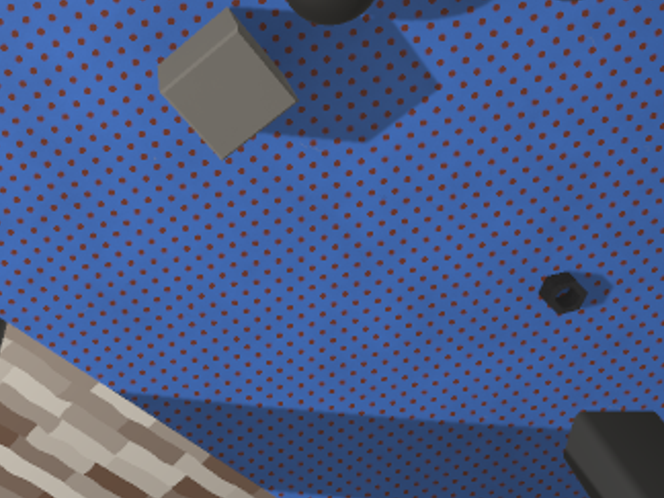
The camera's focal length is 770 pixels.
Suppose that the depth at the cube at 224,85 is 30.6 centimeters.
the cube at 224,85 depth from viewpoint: 30.6 centimeters
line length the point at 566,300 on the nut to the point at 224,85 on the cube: 23.3 centimeters
